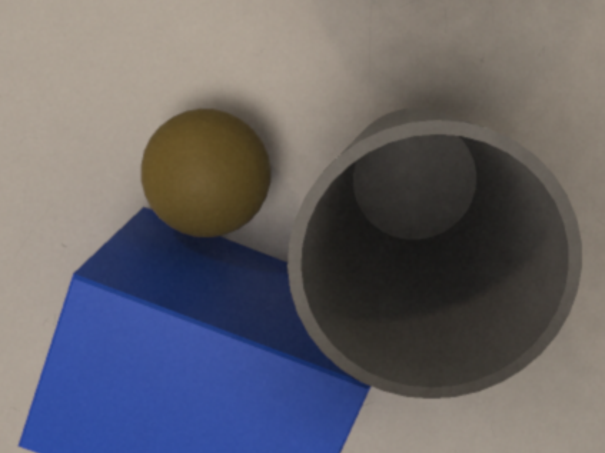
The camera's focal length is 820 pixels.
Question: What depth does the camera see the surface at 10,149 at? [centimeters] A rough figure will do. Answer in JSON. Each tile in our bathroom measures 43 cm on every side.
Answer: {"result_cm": 28}

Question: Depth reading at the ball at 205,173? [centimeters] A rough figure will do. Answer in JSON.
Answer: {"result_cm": 24}

